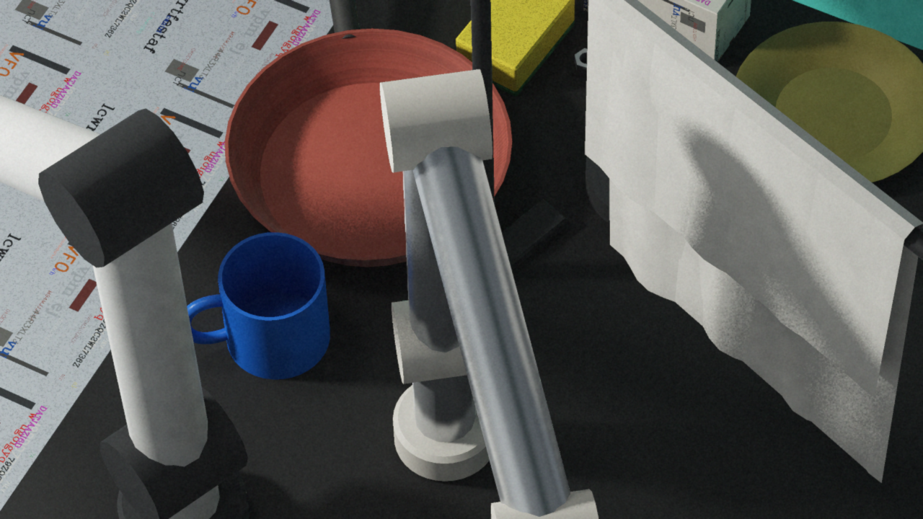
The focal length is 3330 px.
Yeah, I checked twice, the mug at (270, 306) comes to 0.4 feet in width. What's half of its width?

0.2 feet.

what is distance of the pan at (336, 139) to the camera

10.7 feet.

